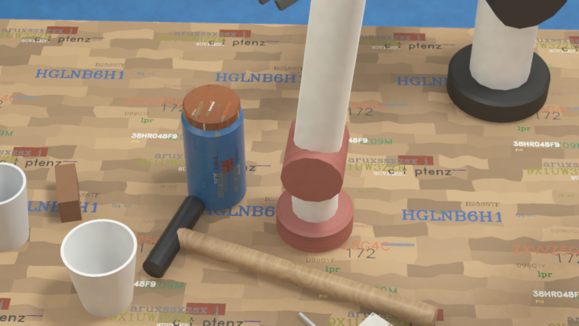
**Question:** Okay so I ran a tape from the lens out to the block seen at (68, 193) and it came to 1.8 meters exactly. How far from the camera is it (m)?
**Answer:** 1.8 meters

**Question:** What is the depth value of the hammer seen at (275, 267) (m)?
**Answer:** 1.72 meters

